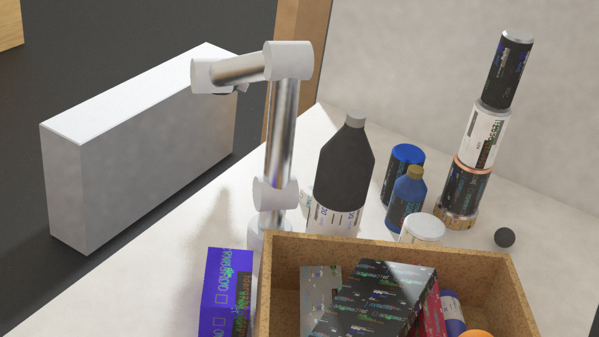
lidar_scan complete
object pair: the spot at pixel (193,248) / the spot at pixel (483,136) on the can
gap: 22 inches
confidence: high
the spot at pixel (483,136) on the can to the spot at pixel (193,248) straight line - 22 inches
